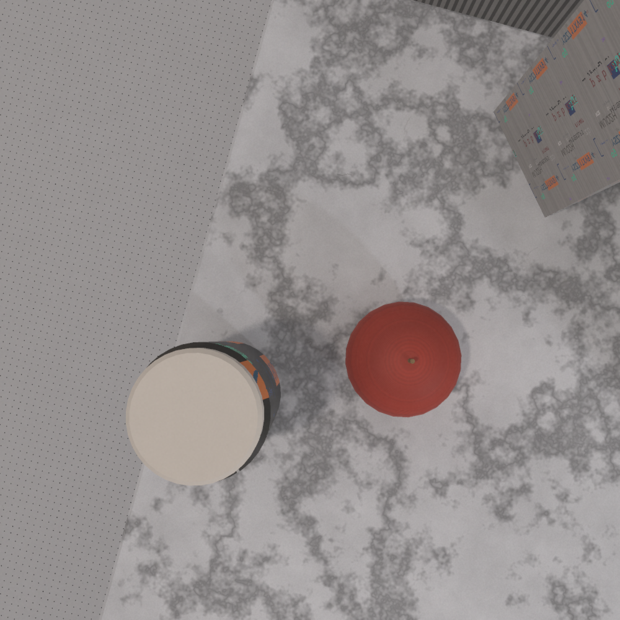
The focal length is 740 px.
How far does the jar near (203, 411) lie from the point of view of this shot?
32 centimeters
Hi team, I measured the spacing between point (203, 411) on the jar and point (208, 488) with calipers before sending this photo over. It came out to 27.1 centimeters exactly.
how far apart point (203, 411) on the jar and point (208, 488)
27.1 centimeters
